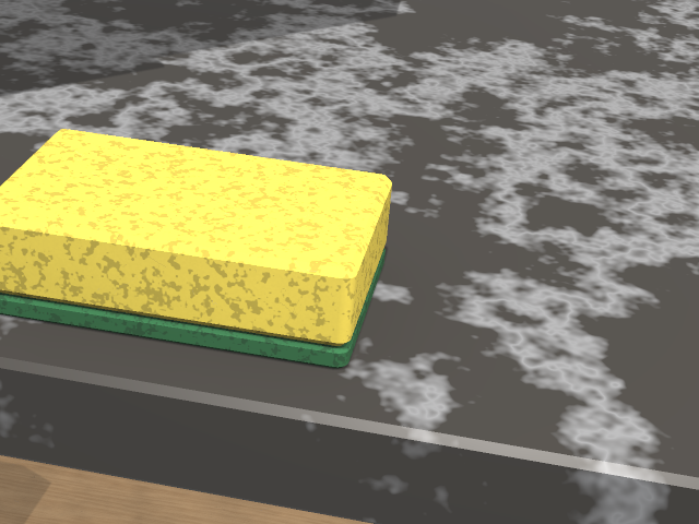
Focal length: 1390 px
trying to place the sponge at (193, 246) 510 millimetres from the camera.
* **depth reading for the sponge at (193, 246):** 350 millimetres
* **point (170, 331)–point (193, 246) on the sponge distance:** 25 millimetres
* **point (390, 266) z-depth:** 411 millimetres
